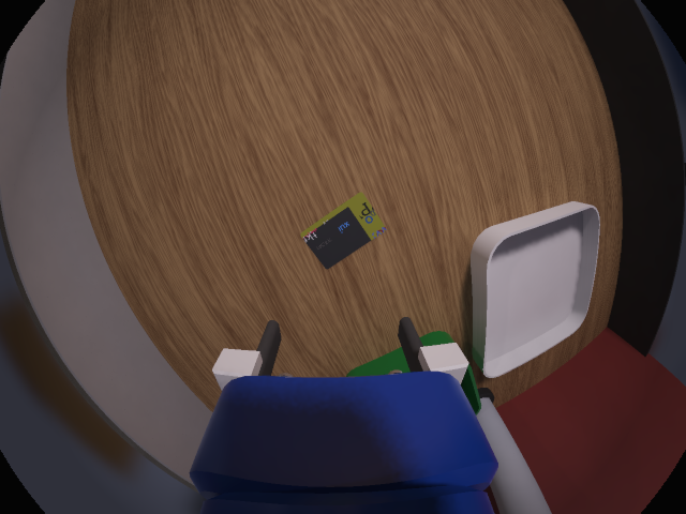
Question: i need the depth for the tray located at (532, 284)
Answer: Approximately 0.311 m.

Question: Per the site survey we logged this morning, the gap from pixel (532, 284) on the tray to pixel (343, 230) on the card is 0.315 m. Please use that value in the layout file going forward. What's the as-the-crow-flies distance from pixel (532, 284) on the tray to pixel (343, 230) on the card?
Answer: 0.315 m.

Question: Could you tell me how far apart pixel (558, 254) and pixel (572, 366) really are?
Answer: Approximately 0.362 m.

